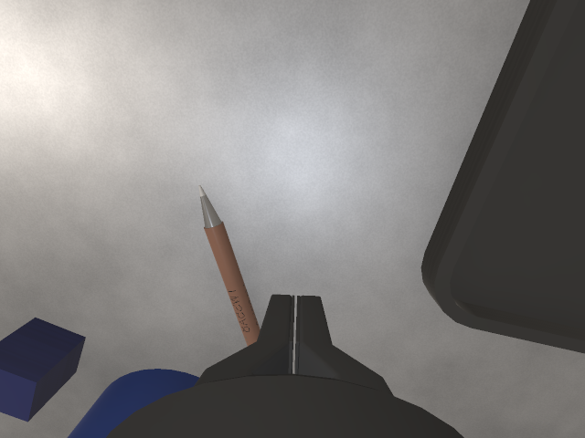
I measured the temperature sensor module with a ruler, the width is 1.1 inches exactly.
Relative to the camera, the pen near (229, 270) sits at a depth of 4.8 inches.
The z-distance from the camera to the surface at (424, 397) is 6 inches.
